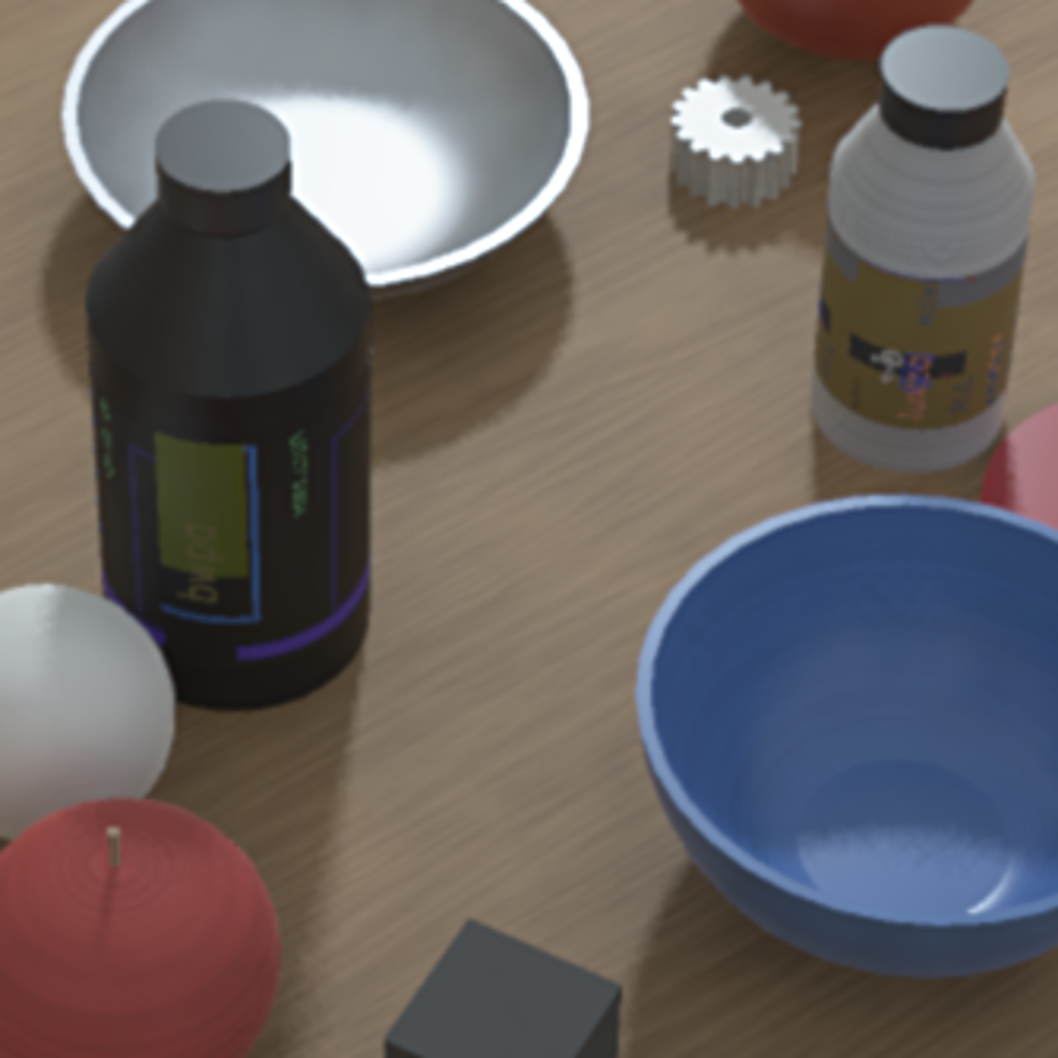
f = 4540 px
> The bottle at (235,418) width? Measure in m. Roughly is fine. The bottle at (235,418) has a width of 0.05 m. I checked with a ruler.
0.05 m
